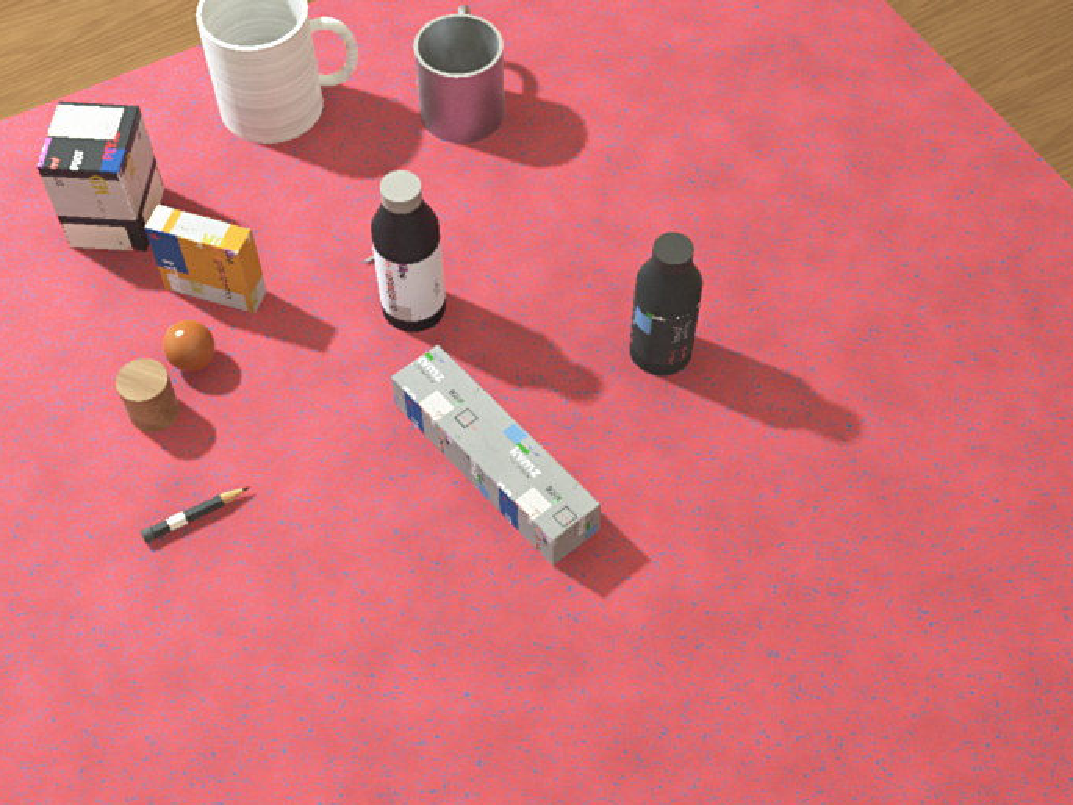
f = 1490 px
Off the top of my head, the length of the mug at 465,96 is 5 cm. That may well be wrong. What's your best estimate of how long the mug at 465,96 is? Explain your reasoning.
Distance from the camera ≈ 128.0 cm
Endpoints: (458, 14), (461, 143)
Apparent span = √((461 - 458)² + (143 - 14)²) = 129 px
Actual span = distance from the camera × apparent span / focal length = 128.0 × 129 / 1490 = 11.1 cm
